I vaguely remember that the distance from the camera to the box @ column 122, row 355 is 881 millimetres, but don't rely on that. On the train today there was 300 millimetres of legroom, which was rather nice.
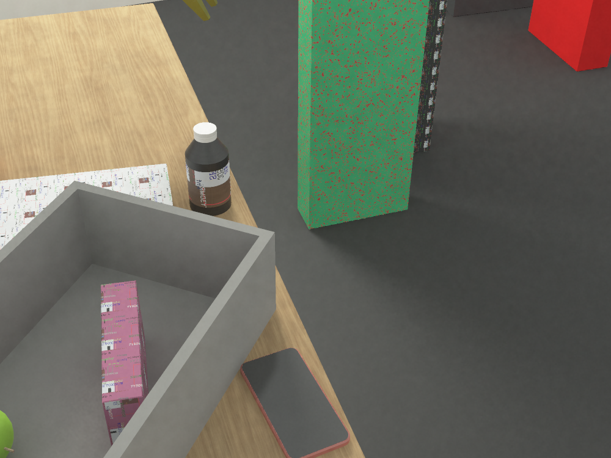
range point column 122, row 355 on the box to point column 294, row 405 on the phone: 190 millimetres
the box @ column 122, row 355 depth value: 854 millimetres
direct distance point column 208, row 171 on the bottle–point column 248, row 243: 199 millimetres
